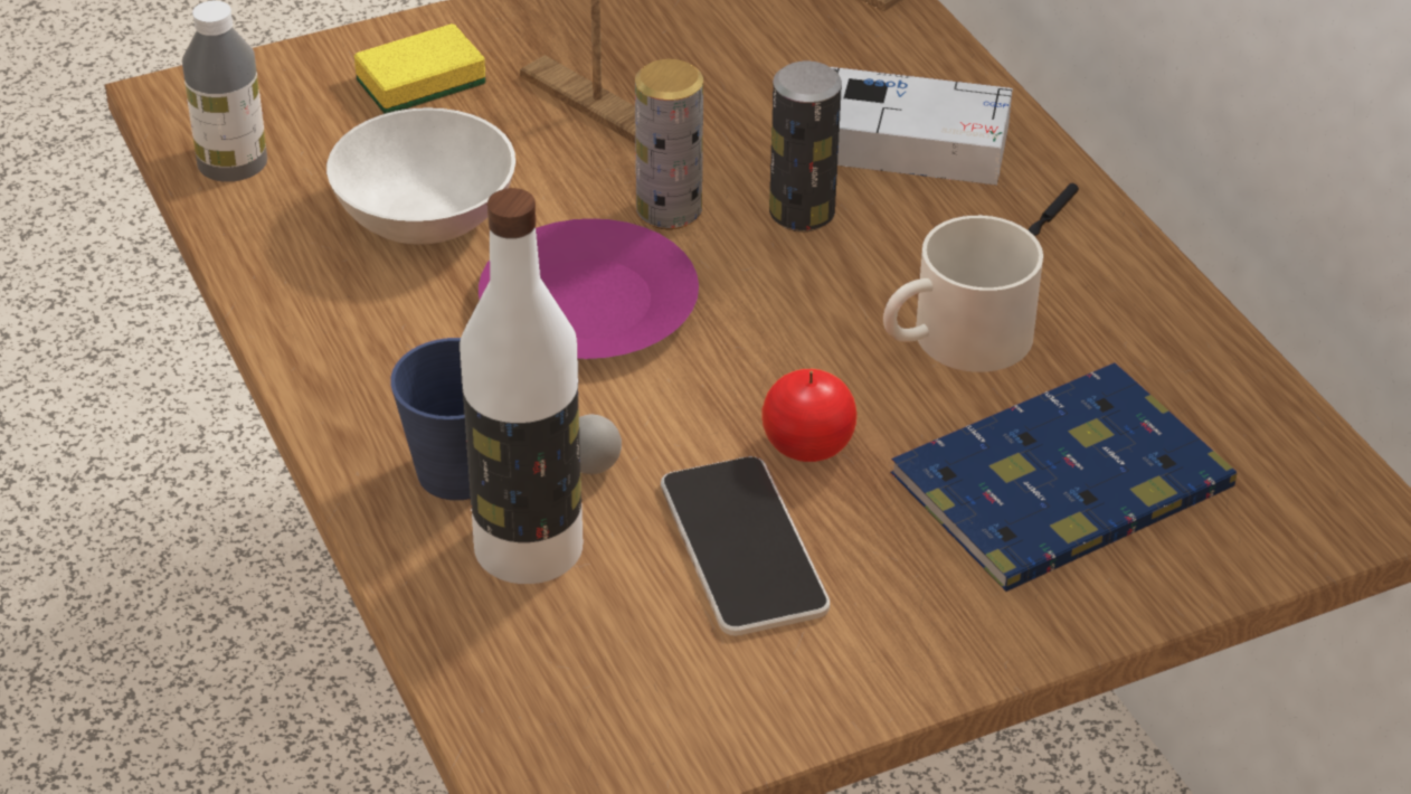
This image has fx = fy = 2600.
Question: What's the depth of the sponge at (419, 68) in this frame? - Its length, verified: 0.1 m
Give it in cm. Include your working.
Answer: Real size ≈ 10.0 cm, as given
Opposite edges: (362, 86), (478, 51)
Size in the image = √((478 − 362)² + (86 − 51)²) = 121 px
Distance from the camera = focal length × real size ÷ size in the image = 2600 × 10.0 ÷ 121 = 214.9 cm
